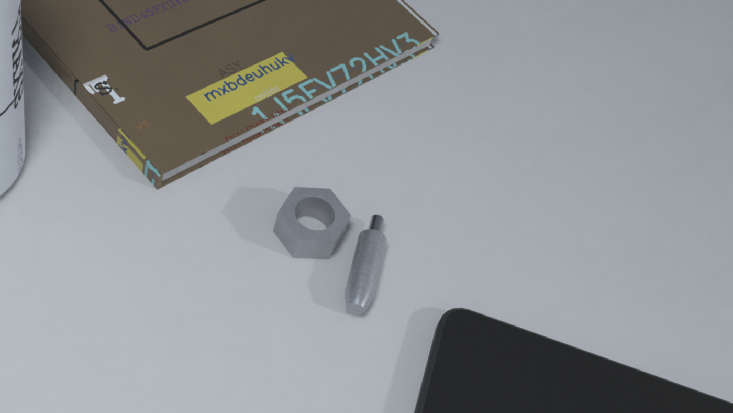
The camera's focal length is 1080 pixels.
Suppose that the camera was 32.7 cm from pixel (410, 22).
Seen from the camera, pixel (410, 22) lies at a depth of 32.7 cm.
